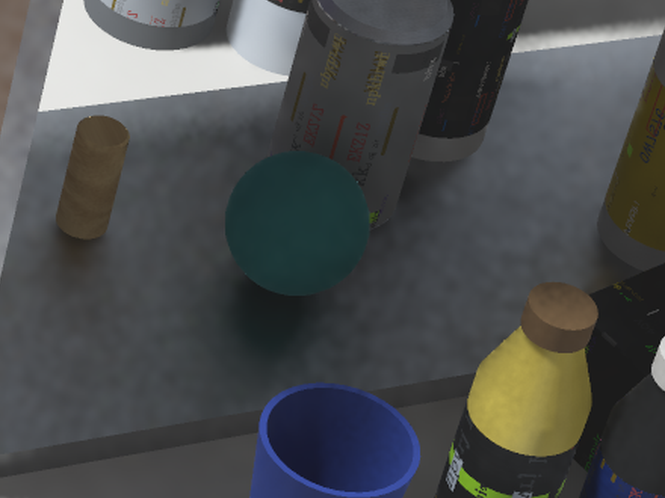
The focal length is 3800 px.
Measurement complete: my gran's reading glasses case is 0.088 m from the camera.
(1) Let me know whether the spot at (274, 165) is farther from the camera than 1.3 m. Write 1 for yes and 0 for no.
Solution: 1
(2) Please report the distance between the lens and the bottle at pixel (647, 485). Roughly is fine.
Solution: 1.6 m
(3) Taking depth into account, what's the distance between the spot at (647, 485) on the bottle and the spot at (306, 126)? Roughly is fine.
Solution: 0.3 m
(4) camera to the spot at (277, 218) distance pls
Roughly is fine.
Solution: 1.7 m
